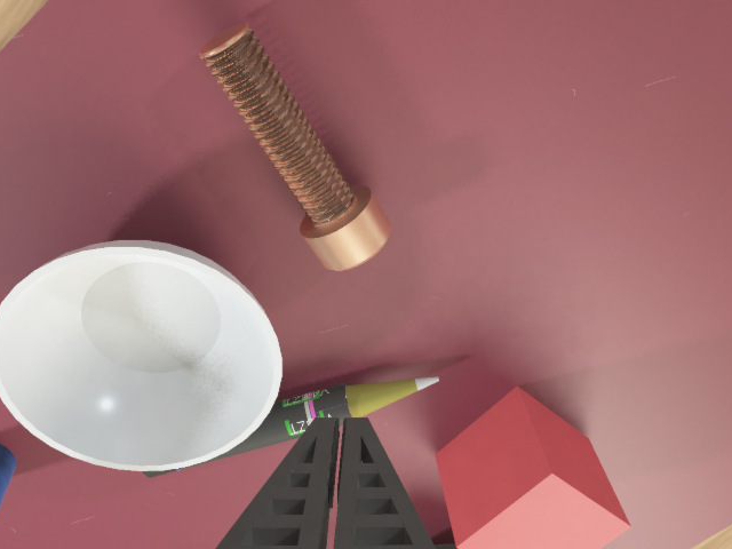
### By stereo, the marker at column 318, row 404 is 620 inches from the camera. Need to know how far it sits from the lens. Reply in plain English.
Roughly 13.4 inches. The 620 inches figure must have the wrong number or unit.

